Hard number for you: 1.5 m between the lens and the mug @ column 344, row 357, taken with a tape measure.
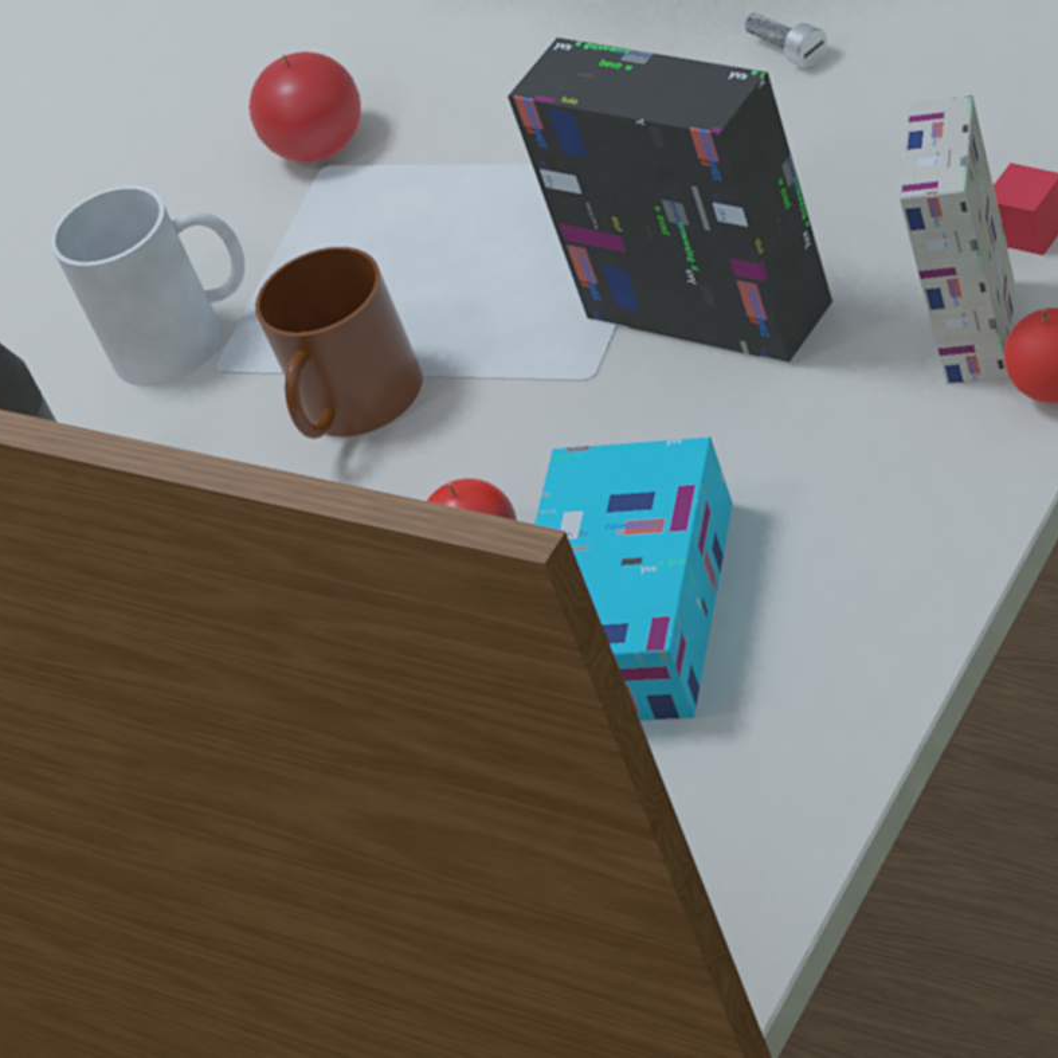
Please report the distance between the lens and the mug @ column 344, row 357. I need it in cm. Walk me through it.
Distance from the camera: about 150.0 cm (given)
There's nothing to calculate: the depth is 150.0 cm.
